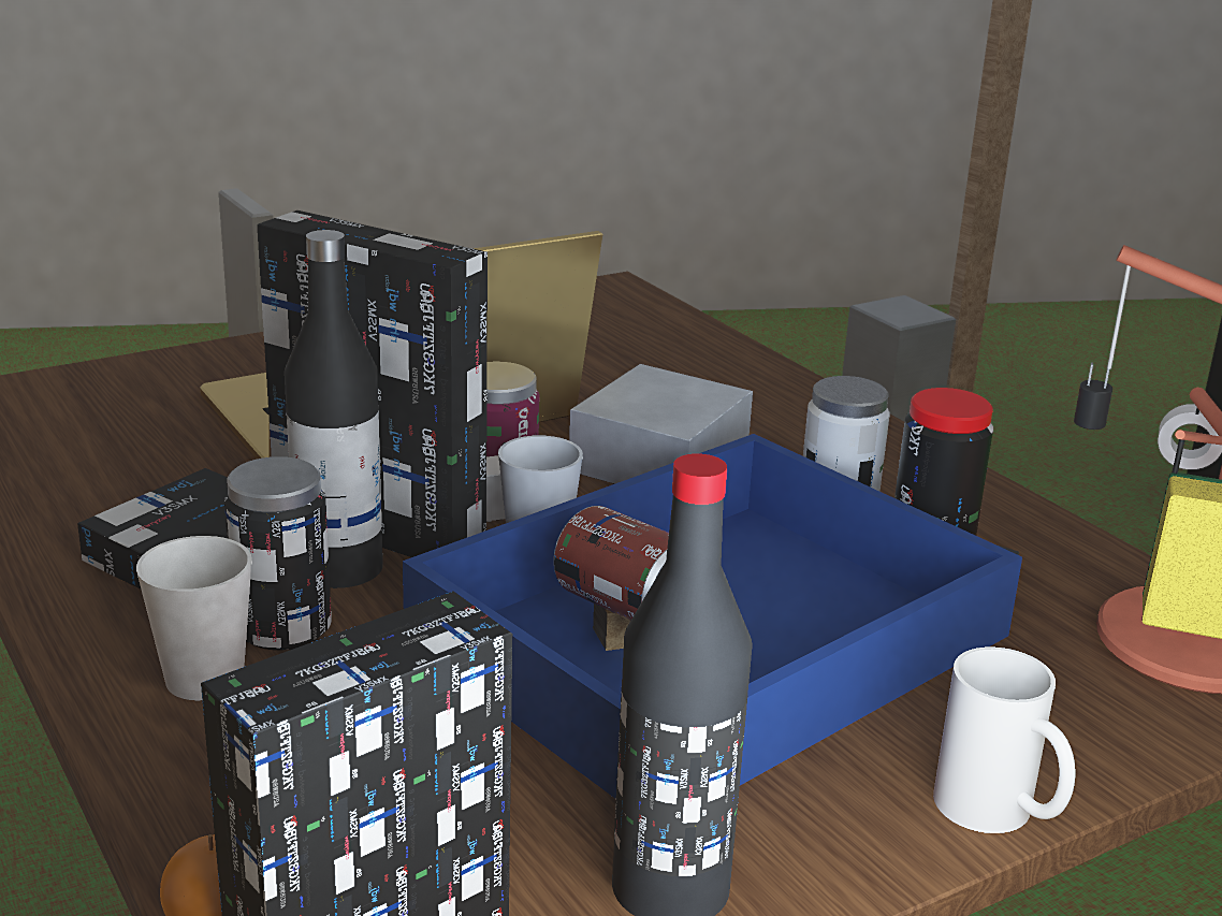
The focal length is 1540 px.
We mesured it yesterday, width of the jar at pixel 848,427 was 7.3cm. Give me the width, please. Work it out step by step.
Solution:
Physical span = 7.3 cm (given)
So the width is 7.3 cm.
